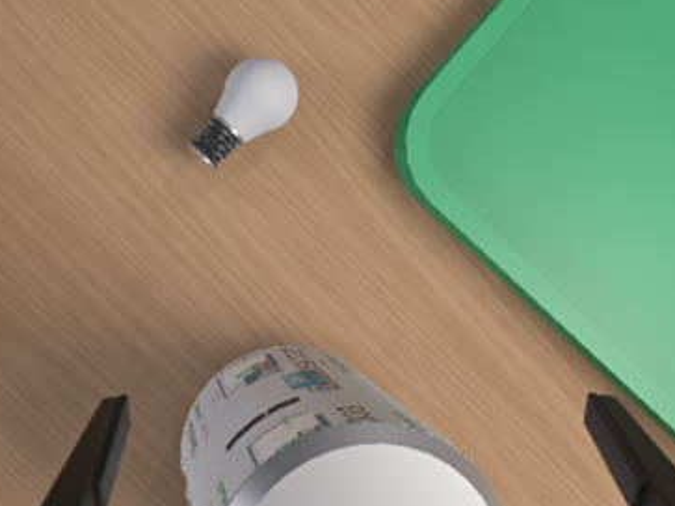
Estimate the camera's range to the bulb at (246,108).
~26.9 centimeters
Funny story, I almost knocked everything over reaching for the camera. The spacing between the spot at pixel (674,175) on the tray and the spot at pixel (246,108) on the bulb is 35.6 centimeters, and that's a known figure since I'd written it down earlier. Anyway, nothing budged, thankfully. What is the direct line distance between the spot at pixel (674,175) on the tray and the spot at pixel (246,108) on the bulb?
35.6 centimeters
